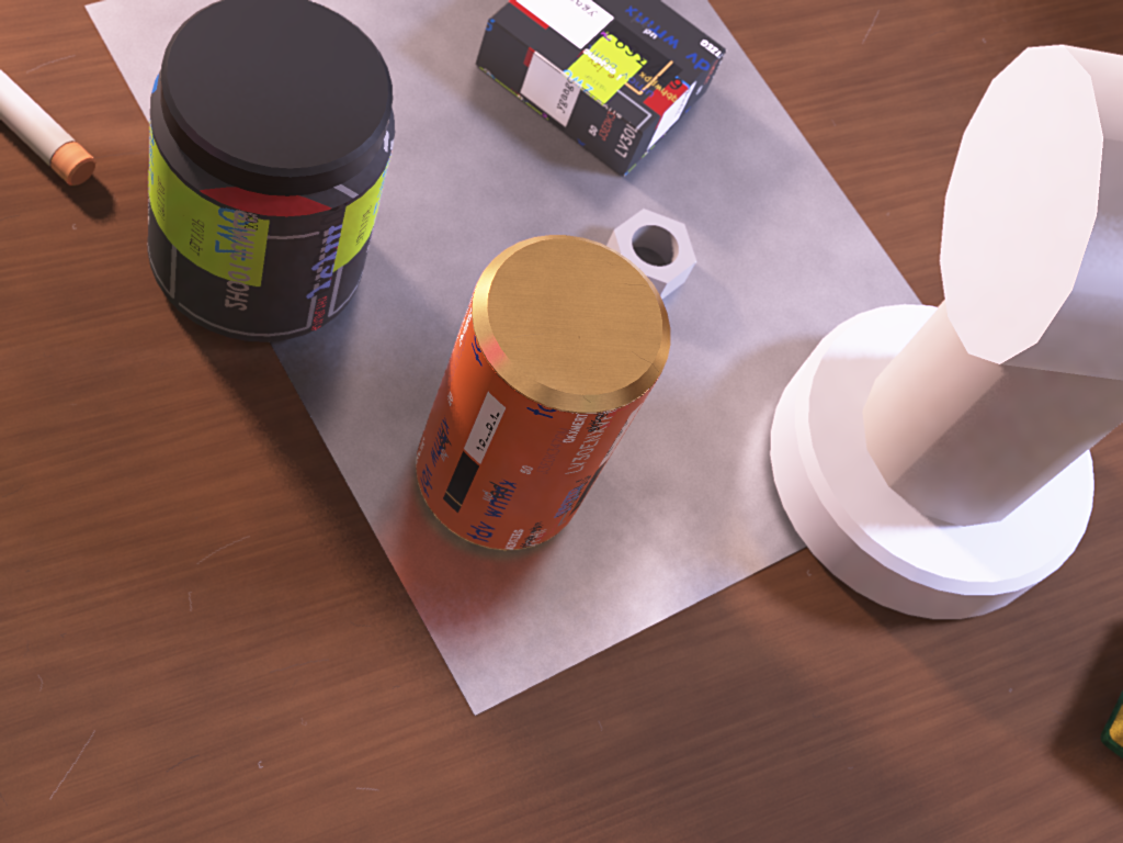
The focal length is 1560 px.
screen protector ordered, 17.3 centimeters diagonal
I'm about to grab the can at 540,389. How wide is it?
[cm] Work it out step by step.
Distance ≈ 51.5 cm
Endpoints: (452, 351), (622, 436)
Span in the image = sqrt((622 - 452)^2 + (436 - 351)^2) = 190 px
Physical span = distance * span in the image / focal length = 51.5 * 190 / 1560 = 6.3 cm
